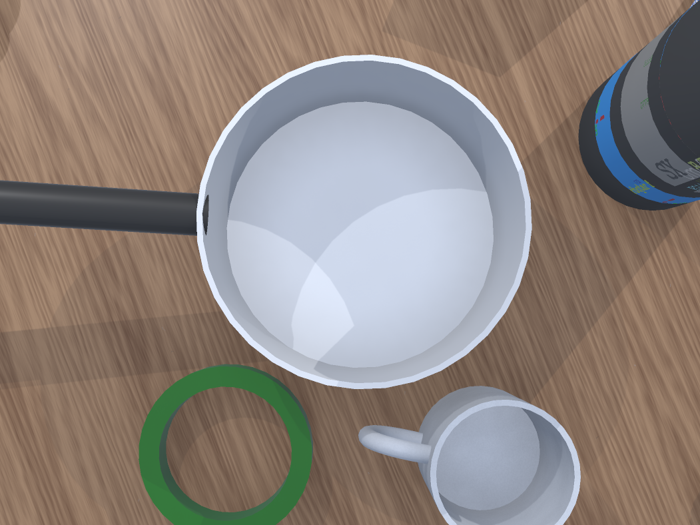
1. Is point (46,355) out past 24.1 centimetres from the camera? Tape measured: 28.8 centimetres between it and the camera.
yes
